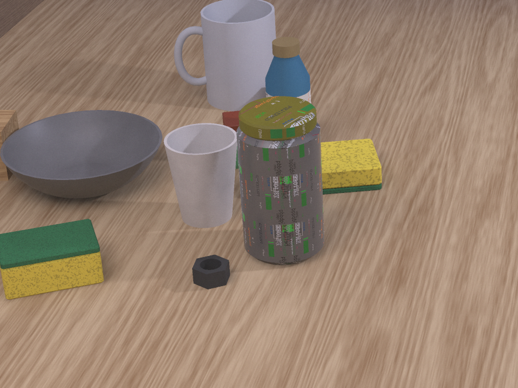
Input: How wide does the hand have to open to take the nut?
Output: about 3 cm
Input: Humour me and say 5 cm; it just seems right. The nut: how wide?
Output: about 3 cm
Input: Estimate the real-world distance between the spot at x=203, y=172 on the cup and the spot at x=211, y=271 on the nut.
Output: about 12 cm
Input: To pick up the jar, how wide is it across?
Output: about 8 cm
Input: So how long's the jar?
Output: about 16 cm
